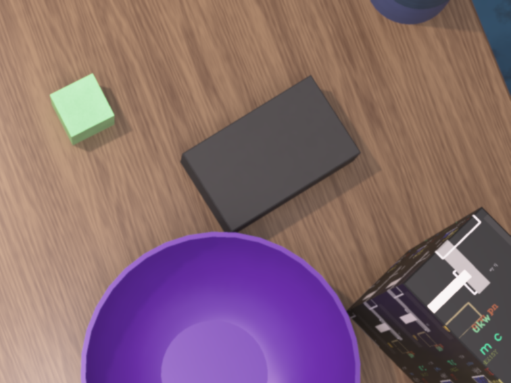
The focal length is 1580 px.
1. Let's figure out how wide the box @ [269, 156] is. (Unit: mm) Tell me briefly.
63 millimetres or so.
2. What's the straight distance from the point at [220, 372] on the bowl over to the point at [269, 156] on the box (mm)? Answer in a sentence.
That's roughly 147 millimetres.
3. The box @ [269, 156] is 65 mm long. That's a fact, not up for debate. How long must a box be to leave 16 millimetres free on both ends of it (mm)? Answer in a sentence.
That comes to 97 millimetres.
